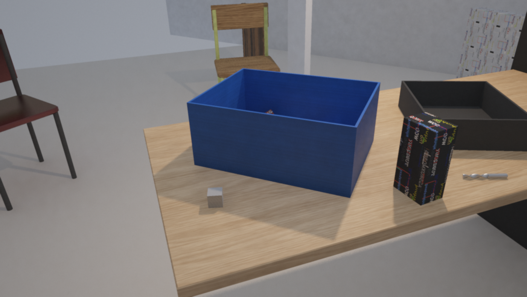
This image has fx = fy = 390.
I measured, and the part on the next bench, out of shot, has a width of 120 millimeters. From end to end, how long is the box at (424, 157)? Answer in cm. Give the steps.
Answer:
Distance from the camera ~ 81.7 cm
Opposite edges: (413, 200), (432, 115)
Span in the image = sqrt((432 - 413)**2 + (200 - 115)**2) = 87 px
Actual span = distance from the camera * span in the image / focal length = 81.7 * 87 / 390 = 18.2 cm
